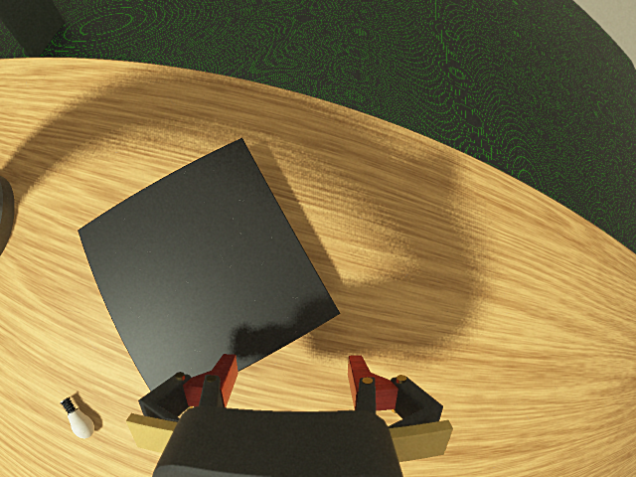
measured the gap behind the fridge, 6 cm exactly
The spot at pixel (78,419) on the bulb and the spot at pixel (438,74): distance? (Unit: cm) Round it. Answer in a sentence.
The straight-line distance between the spot at pixel (78,419) on the bulb and the spot at pixel (438,74) is 172 cm.
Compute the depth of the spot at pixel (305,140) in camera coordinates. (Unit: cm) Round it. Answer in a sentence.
The distance from the camera to the spot at pixel (305,140) is 23 cm.
